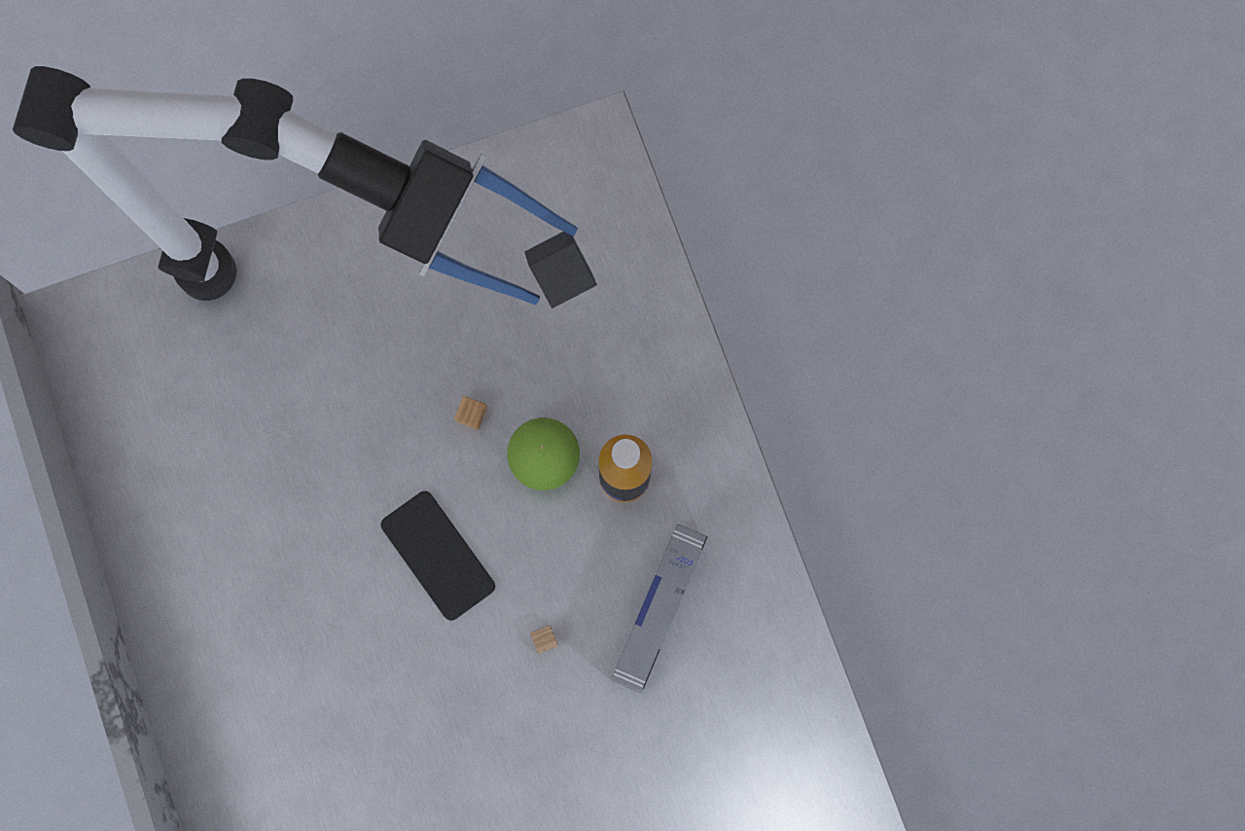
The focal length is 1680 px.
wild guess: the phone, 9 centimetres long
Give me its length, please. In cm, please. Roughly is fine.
14 centimetres.
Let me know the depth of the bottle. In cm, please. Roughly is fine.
182 centimetres.
